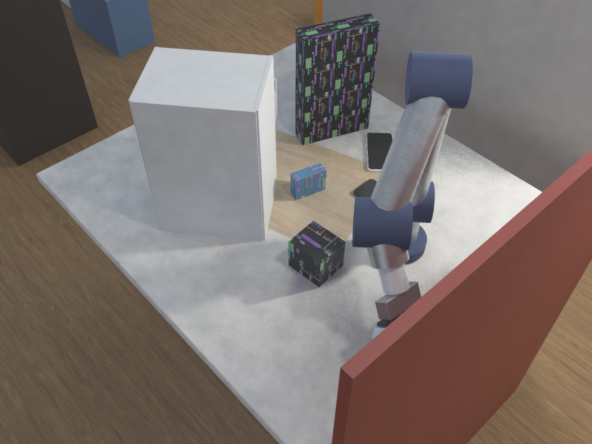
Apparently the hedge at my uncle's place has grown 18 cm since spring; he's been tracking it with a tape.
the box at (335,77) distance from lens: 149 cm.
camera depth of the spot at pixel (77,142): 283 cm.
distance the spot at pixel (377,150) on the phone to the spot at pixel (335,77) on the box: 22 cm.
